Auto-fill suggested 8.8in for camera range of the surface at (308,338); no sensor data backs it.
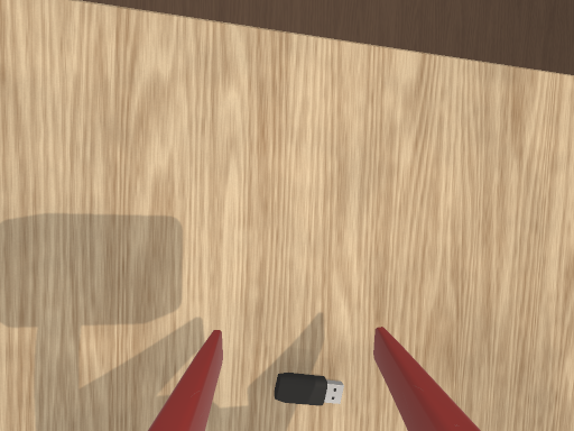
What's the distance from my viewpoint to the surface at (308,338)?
~7.2in

